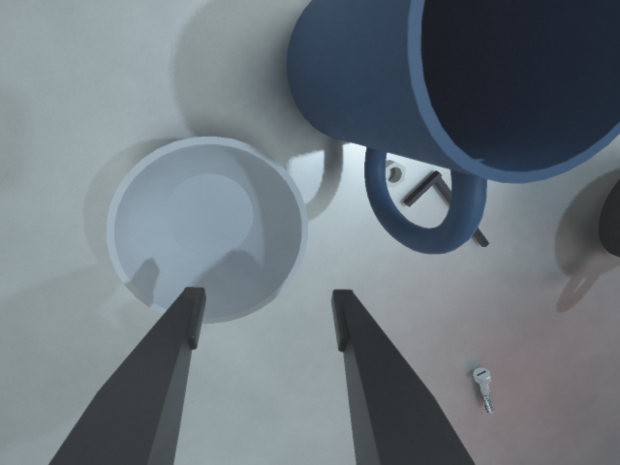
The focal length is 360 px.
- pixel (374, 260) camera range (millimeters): 224
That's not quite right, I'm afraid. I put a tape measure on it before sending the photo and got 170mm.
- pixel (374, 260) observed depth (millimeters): 170
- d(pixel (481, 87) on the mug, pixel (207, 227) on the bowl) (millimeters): 104
